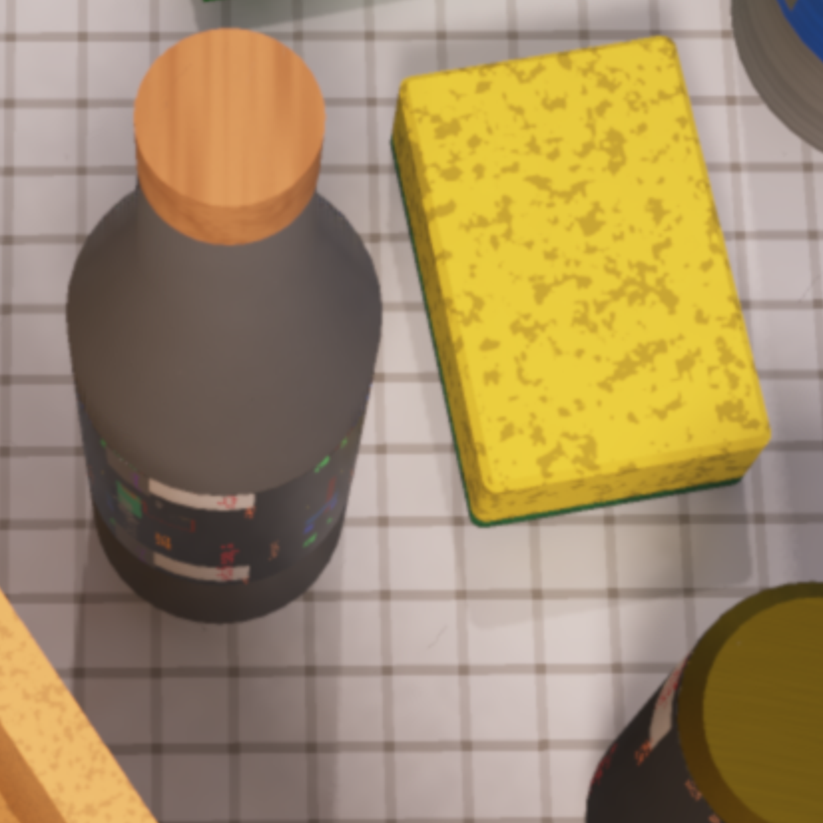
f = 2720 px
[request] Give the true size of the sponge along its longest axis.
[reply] 4.2in
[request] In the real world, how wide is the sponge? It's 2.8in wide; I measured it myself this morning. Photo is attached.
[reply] 2.8in
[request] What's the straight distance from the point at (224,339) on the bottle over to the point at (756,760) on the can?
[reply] 4.9in
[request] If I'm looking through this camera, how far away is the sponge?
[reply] 24.6in
